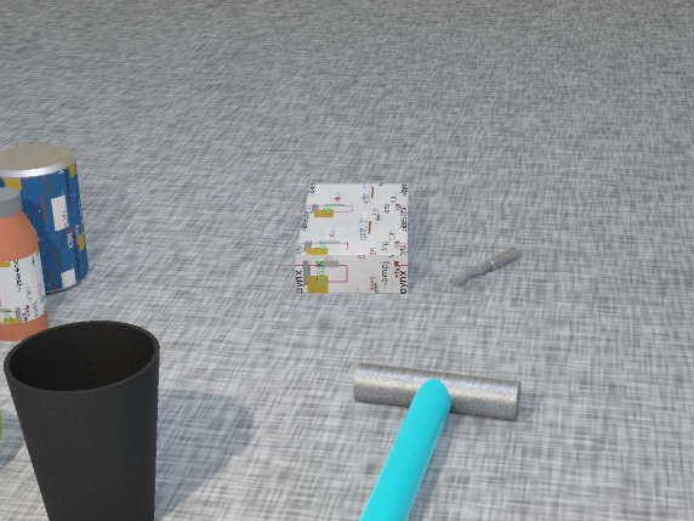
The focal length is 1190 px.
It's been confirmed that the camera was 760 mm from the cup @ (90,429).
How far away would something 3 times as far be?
2280 mm.
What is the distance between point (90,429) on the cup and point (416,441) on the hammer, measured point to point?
247 mm.
